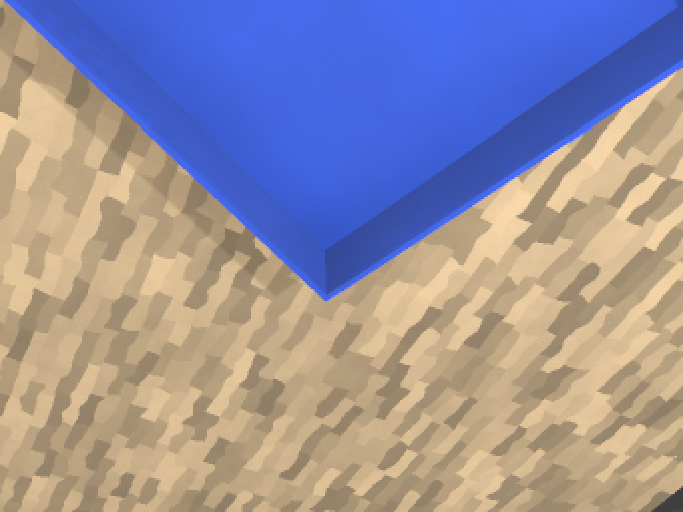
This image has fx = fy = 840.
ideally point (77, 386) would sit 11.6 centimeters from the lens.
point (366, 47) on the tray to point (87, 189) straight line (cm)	15.1
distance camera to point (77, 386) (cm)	48.9
